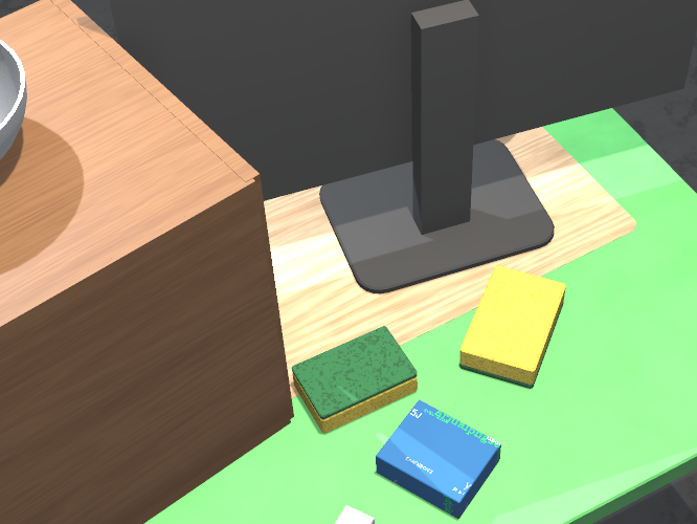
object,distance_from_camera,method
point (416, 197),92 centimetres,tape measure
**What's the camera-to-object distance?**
The camera is 92 centimetres from point (416, 197).

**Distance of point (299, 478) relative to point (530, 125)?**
Straight line: 31.7 centimetres.

